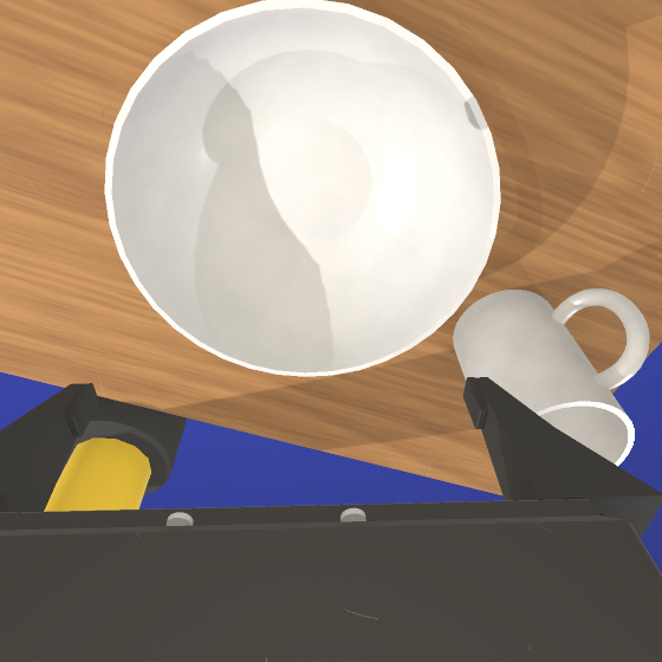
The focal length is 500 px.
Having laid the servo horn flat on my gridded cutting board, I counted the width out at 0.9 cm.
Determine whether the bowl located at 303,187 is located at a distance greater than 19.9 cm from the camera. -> Yes
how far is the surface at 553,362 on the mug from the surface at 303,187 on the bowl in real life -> 16.5 cm
